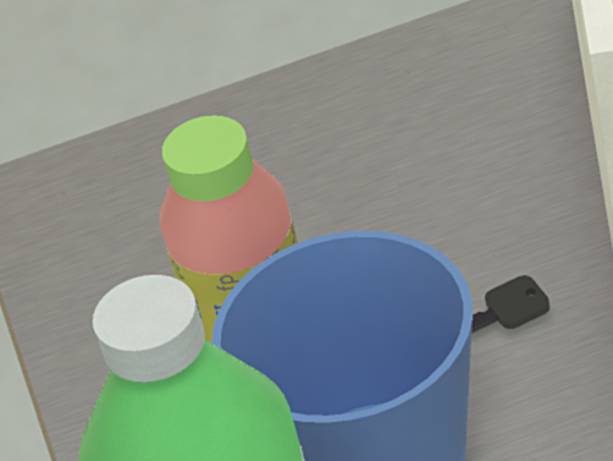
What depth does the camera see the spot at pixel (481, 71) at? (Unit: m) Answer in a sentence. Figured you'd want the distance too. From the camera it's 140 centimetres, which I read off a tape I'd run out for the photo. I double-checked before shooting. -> The range from the camera to the spot at pixel (481, 71) is 1.4 m.
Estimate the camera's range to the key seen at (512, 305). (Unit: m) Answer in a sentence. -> The camera is separated from the key seen at (512, 305) by 1.266 m.
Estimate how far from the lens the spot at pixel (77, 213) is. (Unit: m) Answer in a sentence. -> The camera is separated from the spot at pixel (77, 213) by 1.378 m.
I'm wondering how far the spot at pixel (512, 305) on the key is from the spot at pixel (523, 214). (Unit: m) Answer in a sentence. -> As the crow flies, the spot at pixel (512, 305) on the key to the spot at pixel (523, 214) is 0.067 m.
